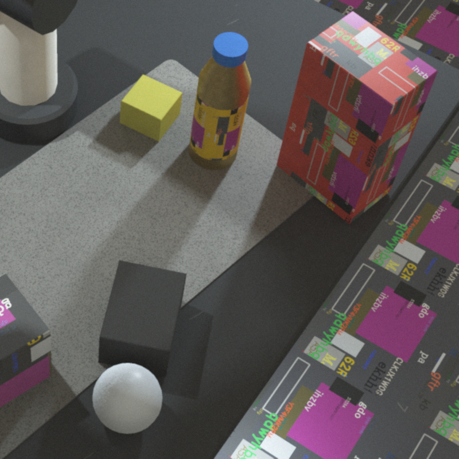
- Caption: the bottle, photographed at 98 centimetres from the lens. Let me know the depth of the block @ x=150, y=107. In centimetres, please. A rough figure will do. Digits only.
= 106
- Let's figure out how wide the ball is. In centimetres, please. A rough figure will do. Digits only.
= 6
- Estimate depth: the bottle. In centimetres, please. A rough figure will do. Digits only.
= 98
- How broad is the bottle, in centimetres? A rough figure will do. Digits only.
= 5
